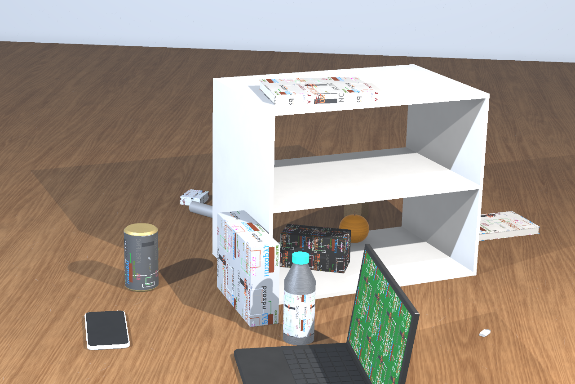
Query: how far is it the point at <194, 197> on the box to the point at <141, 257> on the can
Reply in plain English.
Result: My estimate is 0.56 metres.
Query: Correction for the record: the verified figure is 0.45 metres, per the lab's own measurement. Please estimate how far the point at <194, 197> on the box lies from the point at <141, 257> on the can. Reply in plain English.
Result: Straight line: 0.45 metres.
